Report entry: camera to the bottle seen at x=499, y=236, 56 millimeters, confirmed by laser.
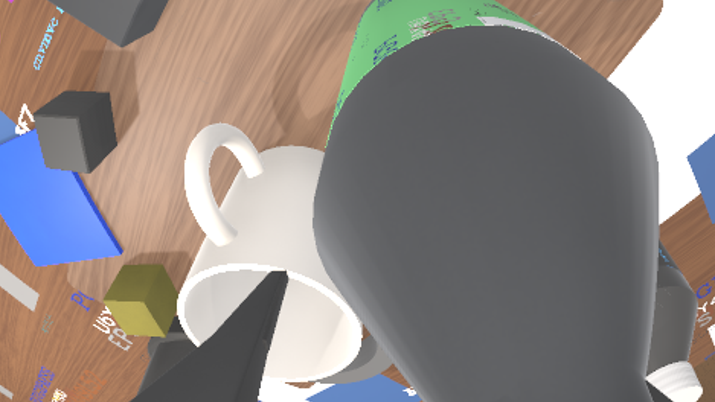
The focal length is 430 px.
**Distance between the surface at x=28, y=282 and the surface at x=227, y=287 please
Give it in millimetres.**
295 millimeters

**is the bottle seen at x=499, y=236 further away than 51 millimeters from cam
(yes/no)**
yes

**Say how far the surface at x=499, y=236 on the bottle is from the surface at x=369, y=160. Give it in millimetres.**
27 millimeters

